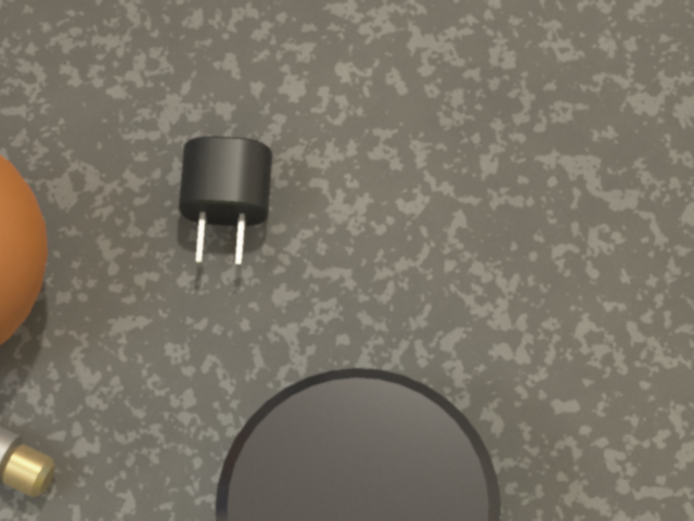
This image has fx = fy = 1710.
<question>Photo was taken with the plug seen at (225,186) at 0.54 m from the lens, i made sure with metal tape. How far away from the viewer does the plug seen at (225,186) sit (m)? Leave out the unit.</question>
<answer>0.54</answer>
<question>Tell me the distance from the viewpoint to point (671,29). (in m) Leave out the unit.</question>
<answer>0.58</answer>
